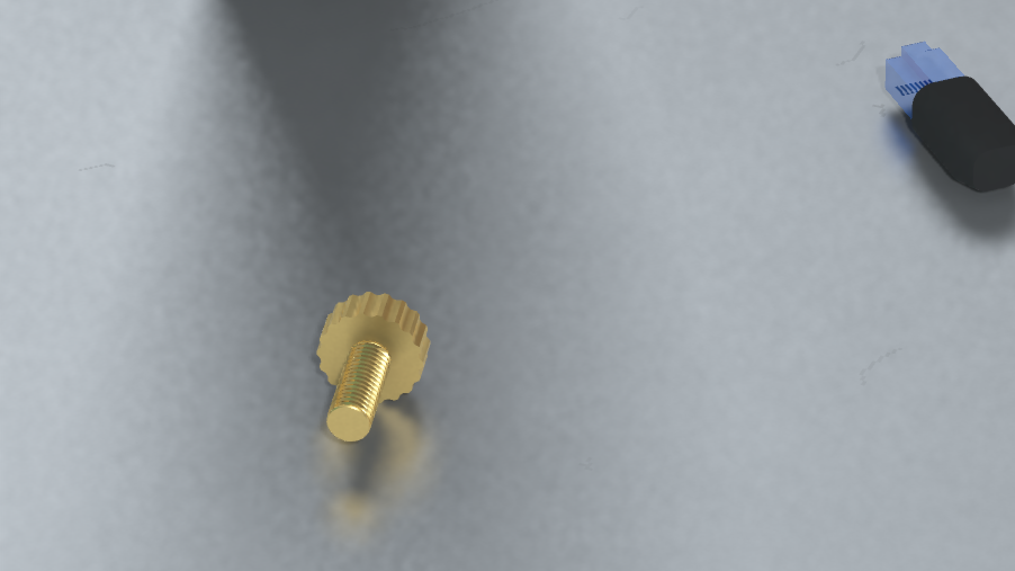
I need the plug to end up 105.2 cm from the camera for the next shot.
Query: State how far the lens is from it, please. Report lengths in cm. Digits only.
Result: 95.5
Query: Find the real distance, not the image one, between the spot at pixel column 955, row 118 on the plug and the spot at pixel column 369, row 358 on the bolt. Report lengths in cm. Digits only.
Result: 13.4
